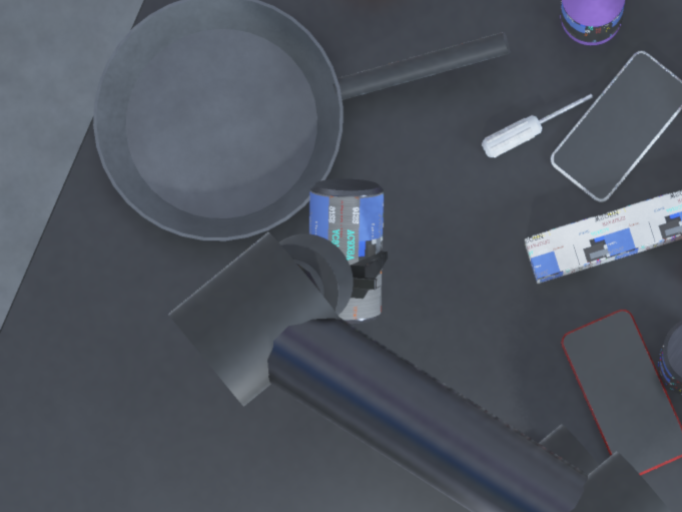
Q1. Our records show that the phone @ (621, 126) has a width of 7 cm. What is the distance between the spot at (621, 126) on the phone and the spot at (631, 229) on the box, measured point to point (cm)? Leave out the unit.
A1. 11

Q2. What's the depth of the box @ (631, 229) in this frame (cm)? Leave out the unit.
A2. 384

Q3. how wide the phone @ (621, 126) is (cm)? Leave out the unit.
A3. 7

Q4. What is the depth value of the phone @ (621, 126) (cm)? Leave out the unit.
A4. 388

